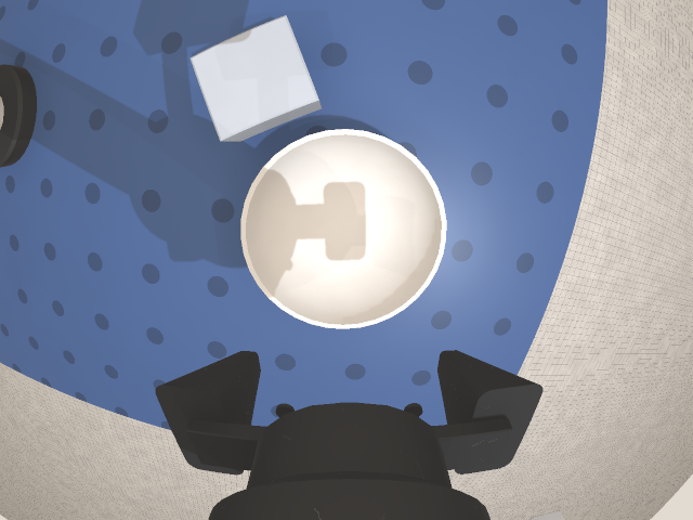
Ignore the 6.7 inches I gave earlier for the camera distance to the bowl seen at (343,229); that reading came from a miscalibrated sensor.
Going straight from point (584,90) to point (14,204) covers 18.9 inches.
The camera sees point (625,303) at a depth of 39.3 inches.
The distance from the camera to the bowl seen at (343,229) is 8.6 inches.
